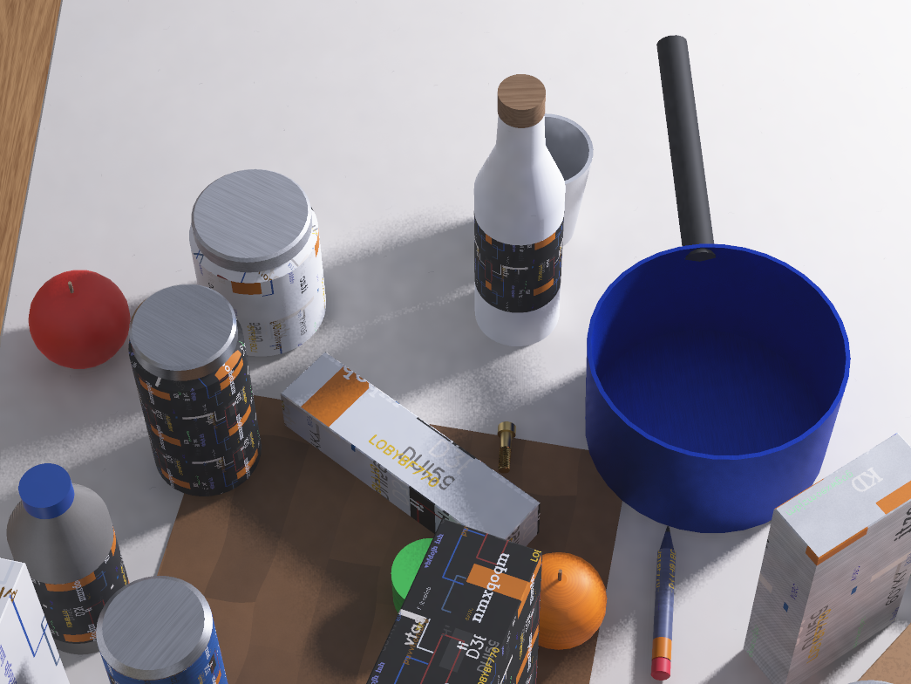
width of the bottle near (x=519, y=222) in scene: 0.058m
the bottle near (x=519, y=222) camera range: 1.318m
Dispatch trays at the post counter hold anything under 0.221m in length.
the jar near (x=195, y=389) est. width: 0.069m
